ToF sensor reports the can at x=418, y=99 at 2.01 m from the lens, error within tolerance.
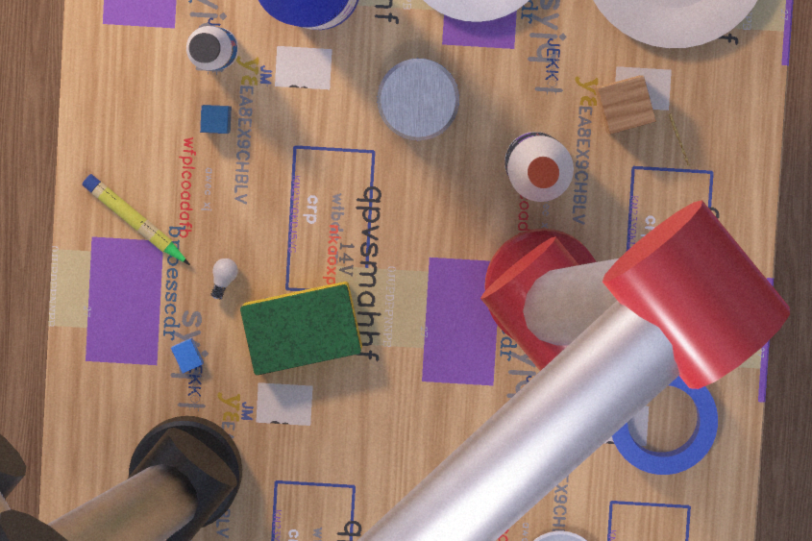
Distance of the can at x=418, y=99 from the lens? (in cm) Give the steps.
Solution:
Distance ≈ 201.0 cm (as stated)
There's nothing to calculate: the depth is 201.0 cm.
